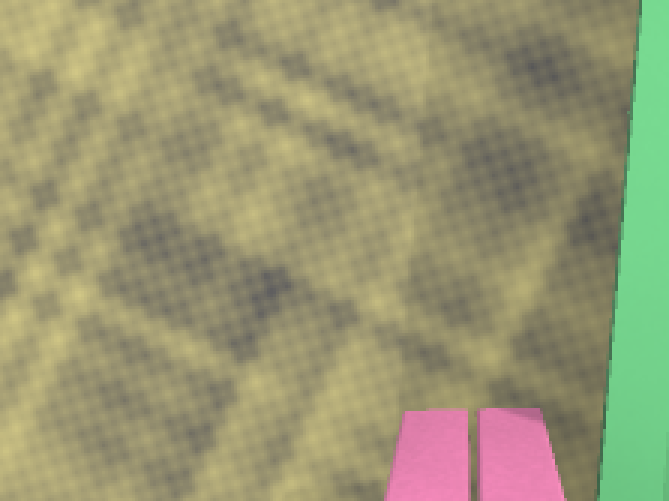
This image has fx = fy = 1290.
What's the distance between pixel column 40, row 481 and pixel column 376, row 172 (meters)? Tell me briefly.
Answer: As the crow flies, pixel column 40, row 481 to pixel column 376, row 172 is 0.051 meters.
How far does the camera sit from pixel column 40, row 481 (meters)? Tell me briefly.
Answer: Pixel column 40, row 481 has a depth from the camera of 0.149 meters.
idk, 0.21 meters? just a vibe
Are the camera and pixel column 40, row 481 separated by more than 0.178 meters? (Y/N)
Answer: N.
